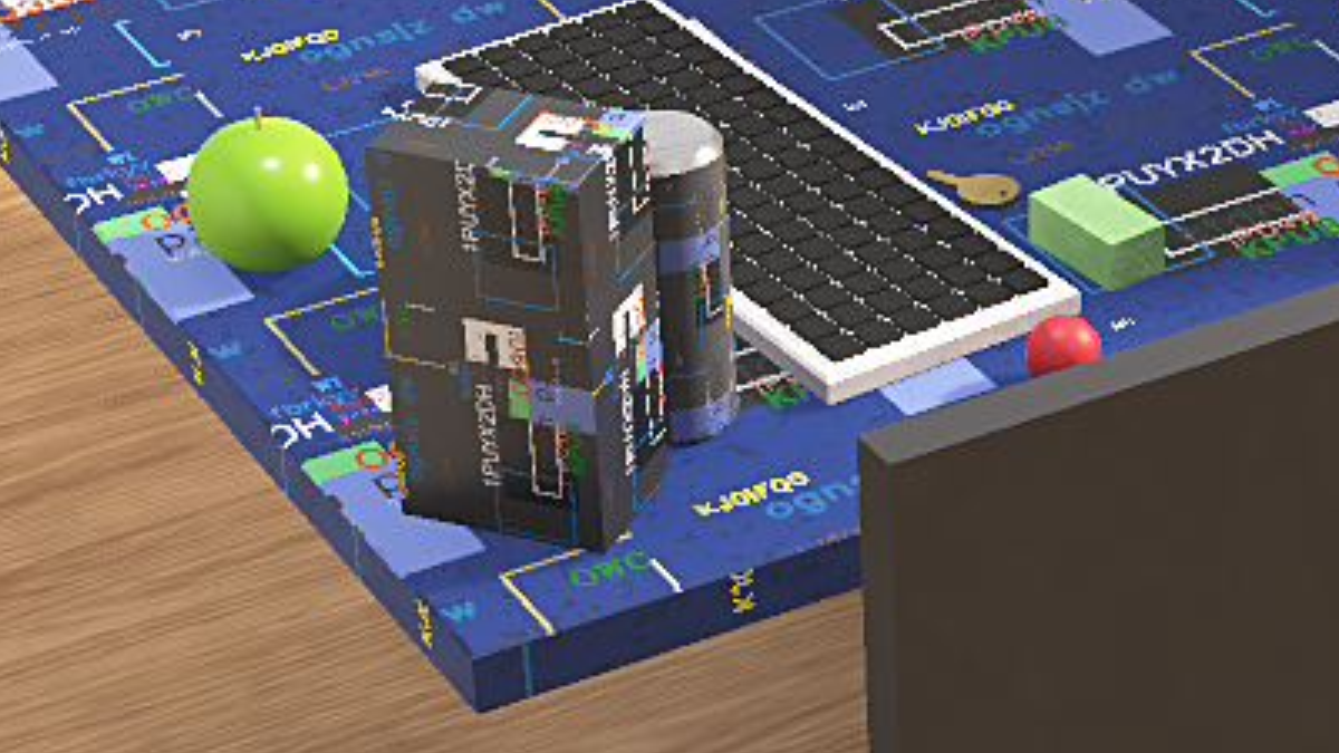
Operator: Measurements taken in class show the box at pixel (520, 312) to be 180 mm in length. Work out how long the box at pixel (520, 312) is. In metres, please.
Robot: 0.18 m
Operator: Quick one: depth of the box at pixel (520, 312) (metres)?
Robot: approx. 1.81 m
